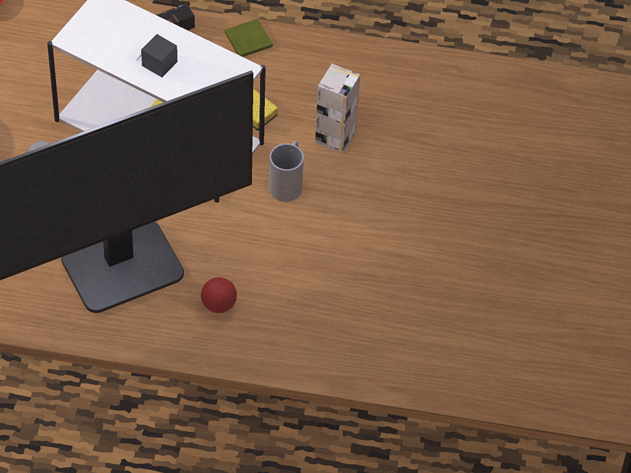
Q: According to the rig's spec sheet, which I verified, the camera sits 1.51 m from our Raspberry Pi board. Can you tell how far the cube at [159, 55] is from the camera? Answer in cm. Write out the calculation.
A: Physical size: about 7.5 cm
Endpoints: (144, 46), (174, 64)
Size in the image = sqrt((174 - 144)^2 + (64 - 46)^2) = 35 px
Focal length: about 2370 px
Depth = focal length * physical size / size in the image = 2370 * 7.5 / 35 = 507.9 cm
